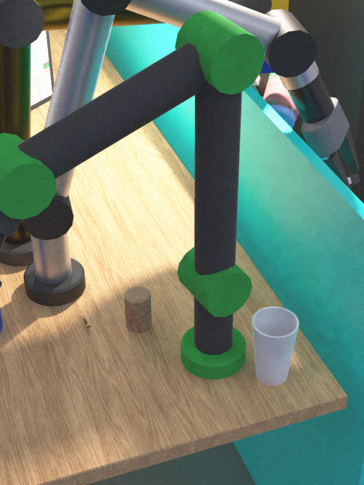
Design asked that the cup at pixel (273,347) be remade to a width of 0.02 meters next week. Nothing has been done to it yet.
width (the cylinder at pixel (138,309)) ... 0.04 meters.
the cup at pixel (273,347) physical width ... 0.06 meters.
